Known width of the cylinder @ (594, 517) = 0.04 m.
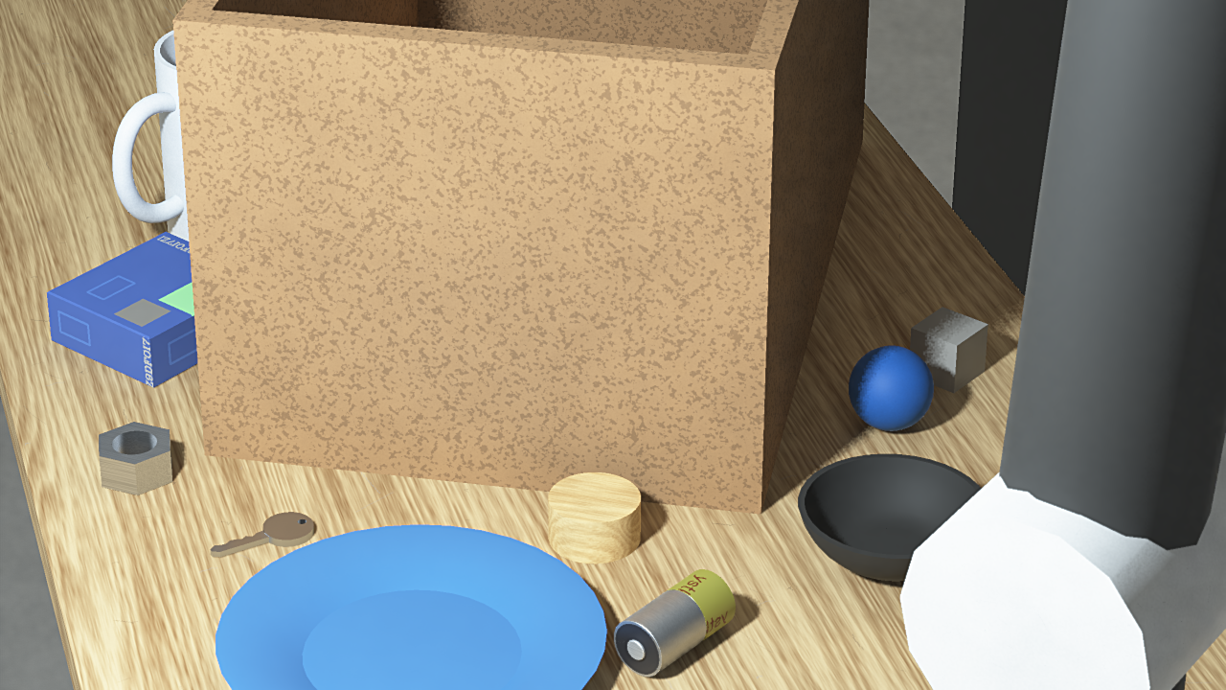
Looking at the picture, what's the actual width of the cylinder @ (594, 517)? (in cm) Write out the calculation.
Real span ≈ 4.0 cm (as stated)
So the width is 4.0 cm.
